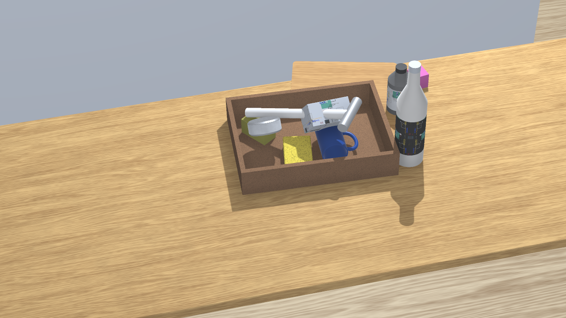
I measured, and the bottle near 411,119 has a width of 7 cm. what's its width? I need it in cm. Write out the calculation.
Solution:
True size ≈ 7.0 cm (as stated)
Answer: 7.0 cm
